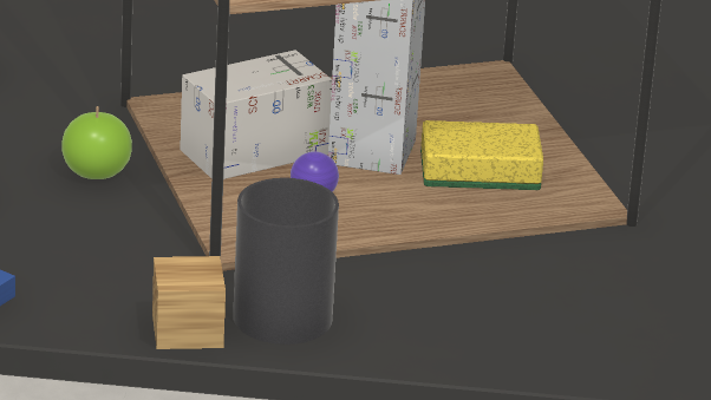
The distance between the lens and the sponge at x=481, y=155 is 8.8 ft.
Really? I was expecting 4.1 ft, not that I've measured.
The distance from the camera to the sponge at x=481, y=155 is 8.8 ft.
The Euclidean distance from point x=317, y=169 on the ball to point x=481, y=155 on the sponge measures 0.5 ft.
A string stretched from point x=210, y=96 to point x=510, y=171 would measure 0.9 ft.
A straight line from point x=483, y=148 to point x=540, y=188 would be 0.2 ft long.
